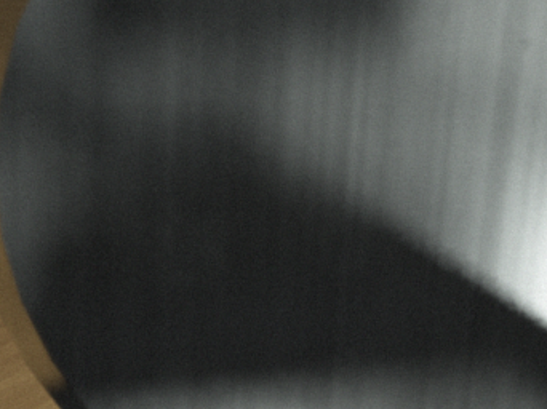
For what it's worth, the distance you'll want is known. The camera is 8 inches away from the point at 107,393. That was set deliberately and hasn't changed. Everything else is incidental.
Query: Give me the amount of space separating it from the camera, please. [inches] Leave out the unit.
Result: 8
